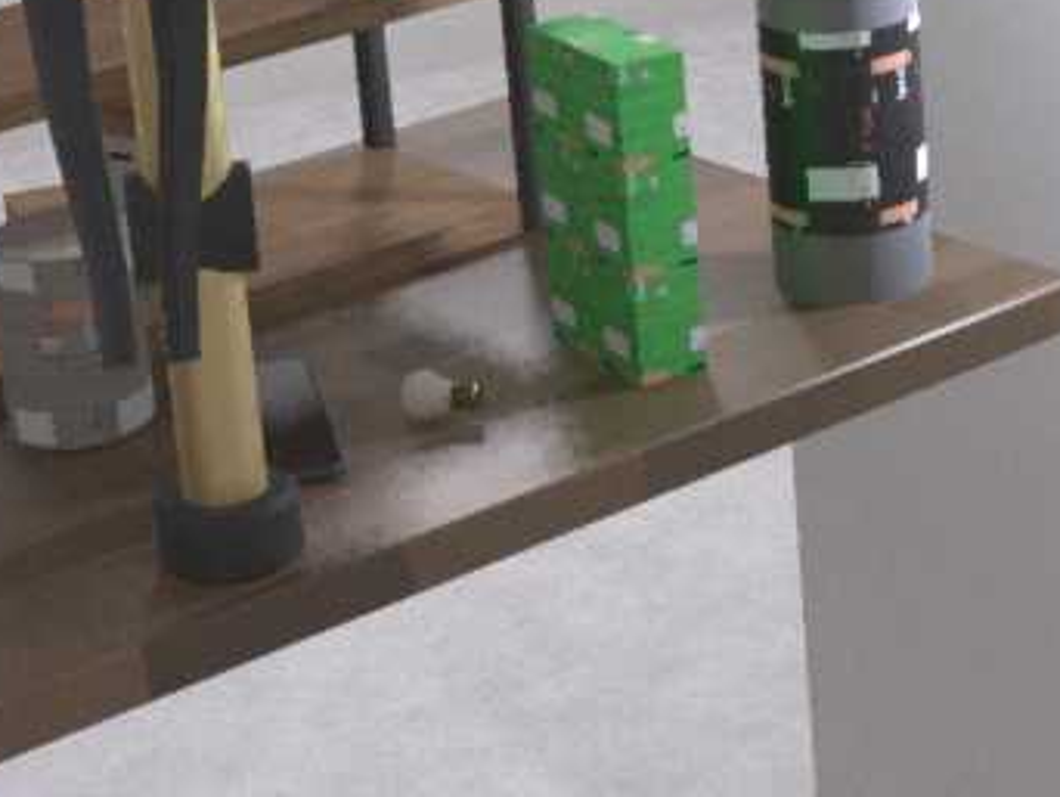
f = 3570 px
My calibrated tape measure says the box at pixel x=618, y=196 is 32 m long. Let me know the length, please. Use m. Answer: About 0.19 m, going by the photo. Is 32 m a typo?
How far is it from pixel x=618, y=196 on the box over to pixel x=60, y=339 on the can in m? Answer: 0.29 m or so.
